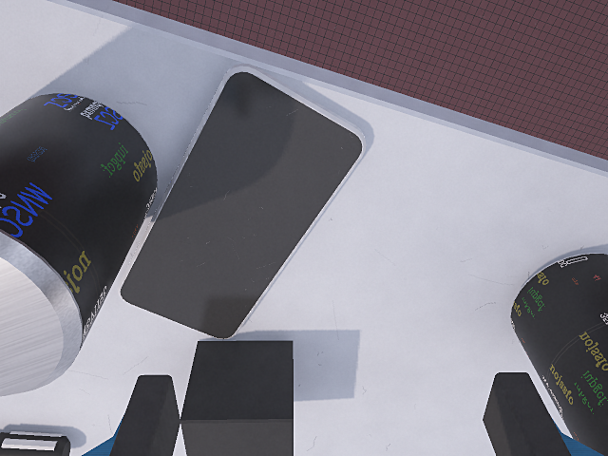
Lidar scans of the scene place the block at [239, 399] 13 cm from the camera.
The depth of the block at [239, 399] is 13 cm.
